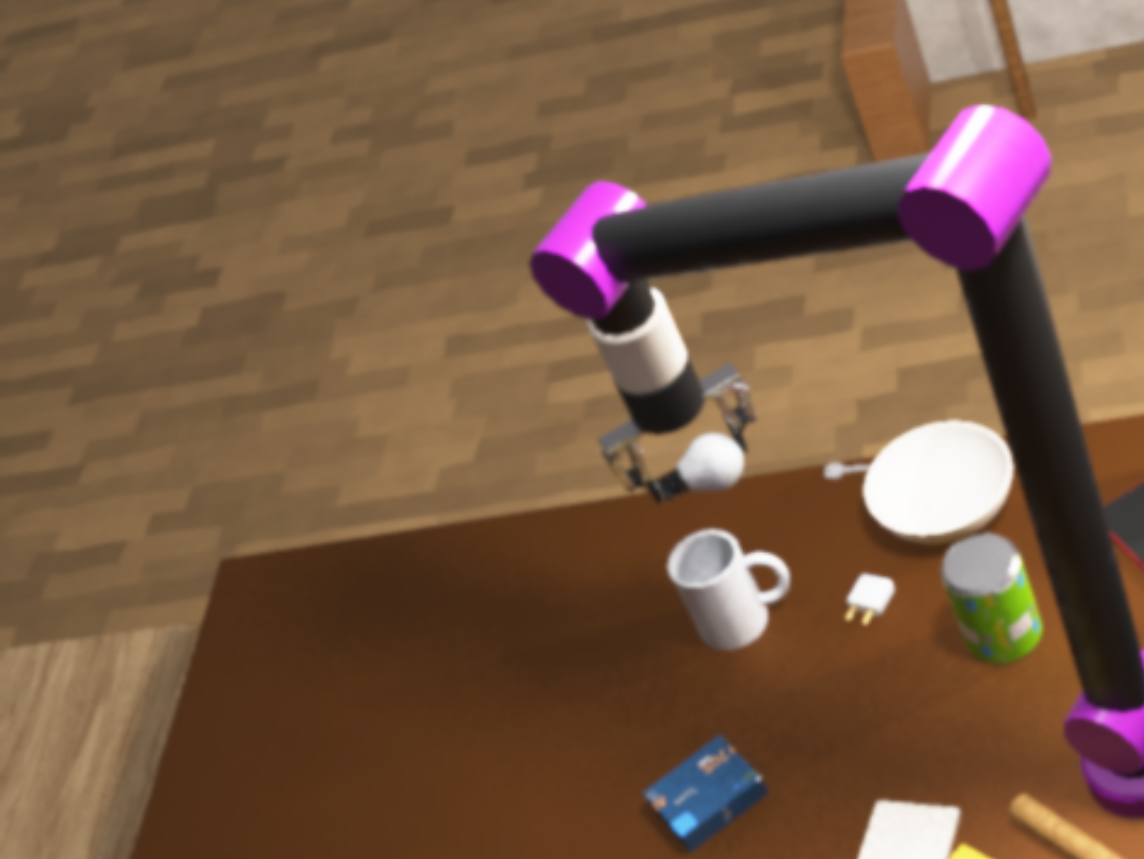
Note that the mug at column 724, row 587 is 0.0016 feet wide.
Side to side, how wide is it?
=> It looks closer to 0.3 feet, so I'd double-check that 0.0016 feet.
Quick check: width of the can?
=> approximately 0.2 feet
